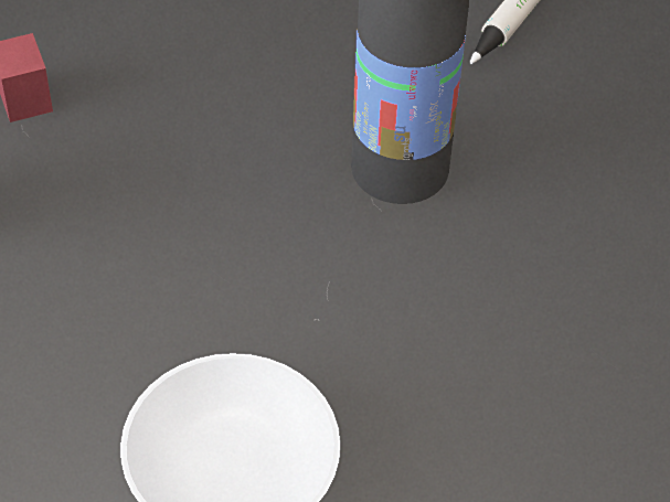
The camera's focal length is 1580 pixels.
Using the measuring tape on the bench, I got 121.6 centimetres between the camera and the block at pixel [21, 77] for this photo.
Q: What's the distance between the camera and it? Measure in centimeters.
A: 121.6 centimetres from the camera.
